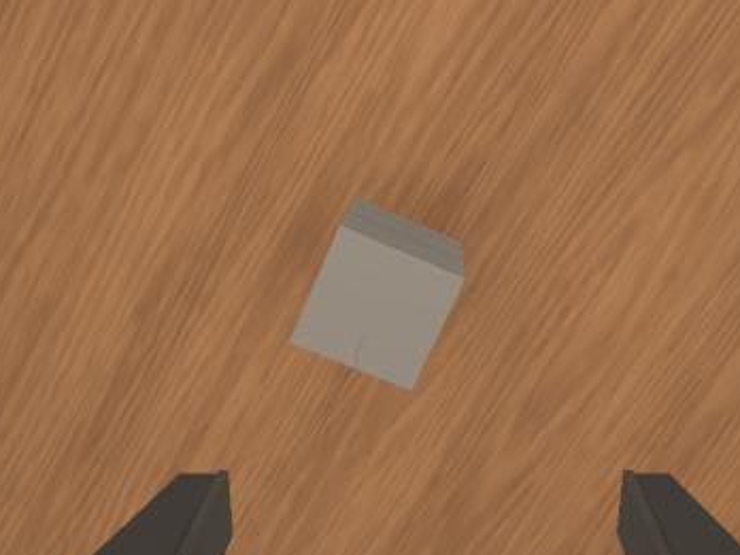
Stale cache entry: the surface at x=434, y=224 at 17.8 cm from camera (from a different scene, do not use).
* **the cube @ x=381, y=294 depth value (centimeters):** 17.1
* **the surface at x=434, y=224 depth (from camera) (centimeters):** 19.8
